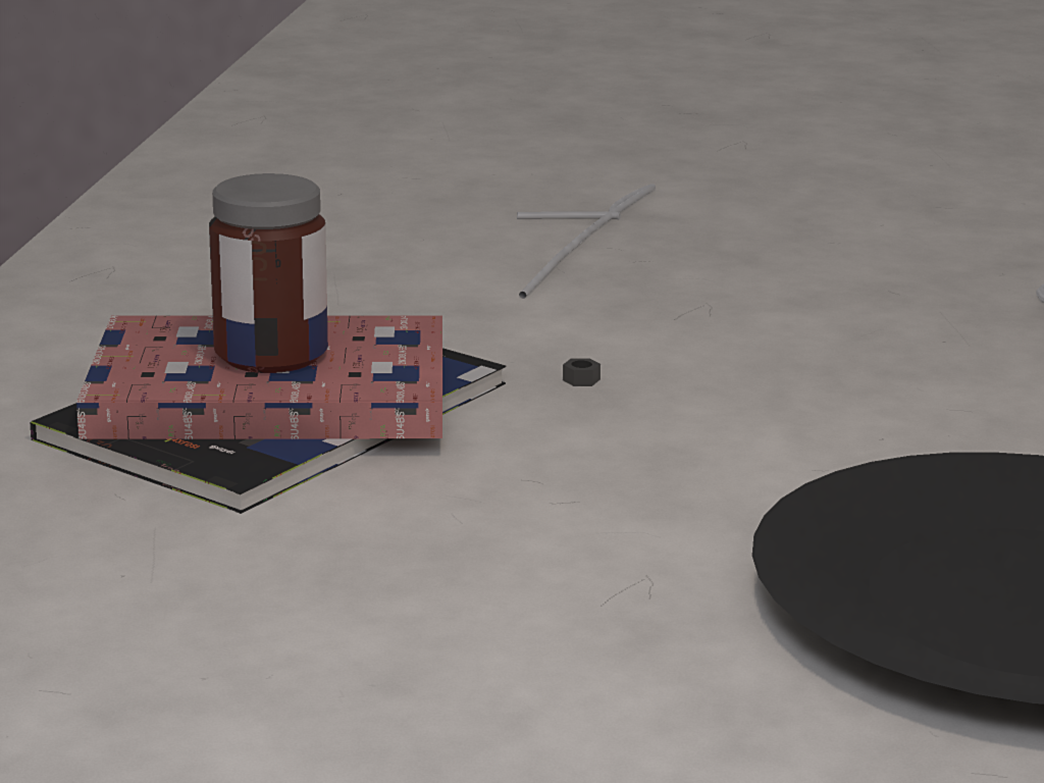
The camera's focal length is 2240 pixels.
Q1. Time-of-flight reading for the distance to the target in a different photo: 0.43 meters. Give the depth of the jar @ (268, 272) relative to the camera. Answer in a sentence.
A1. It's 1.191 meters away.

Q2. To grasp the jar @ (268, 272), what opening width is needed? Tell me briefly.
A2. The jar @ (268, 272): about 0.061 meters.

